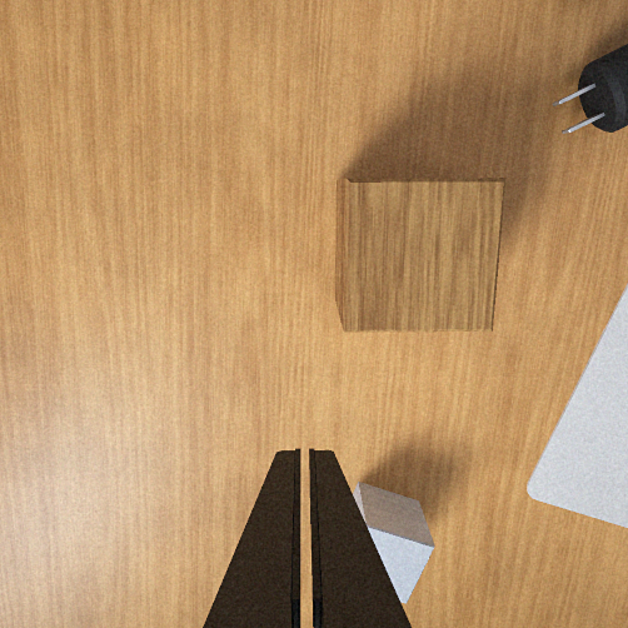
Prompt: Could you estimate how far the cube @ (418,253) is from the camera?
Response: 0.178 m

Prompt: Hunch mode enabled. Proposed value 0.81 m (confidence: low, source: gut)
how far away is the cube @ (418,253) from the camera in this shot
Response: 0.178 m

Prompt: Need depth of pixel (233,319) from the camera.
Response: 0.243 m

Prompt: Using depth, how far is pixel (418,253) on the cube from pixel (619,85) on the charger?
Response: 0.109 m

